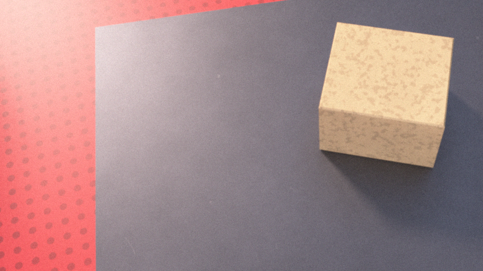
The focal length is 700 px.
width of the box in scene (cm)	7
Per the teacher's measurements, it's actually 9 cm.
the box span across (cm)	9
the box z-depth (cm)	51
